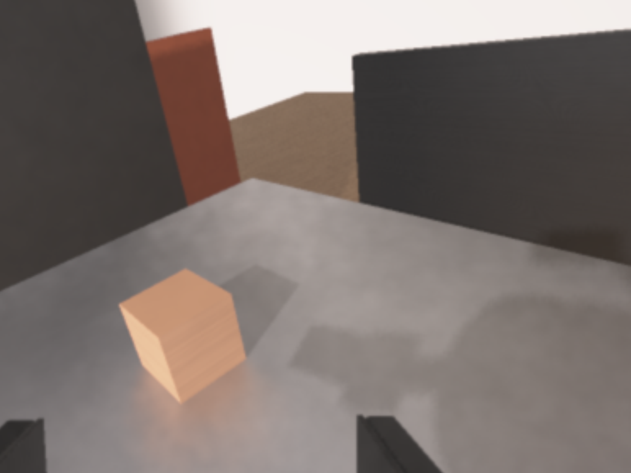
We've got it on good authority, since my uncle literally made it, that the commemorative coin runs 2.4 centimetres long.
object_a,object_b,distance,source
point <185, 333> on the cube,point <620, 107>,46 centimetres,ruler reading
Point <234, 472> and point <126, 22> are 62.3 centimetres apart.
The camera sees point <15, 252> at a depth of 54.6 centimetres.
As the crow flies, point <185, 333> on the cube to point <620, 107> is 46 centimetres.
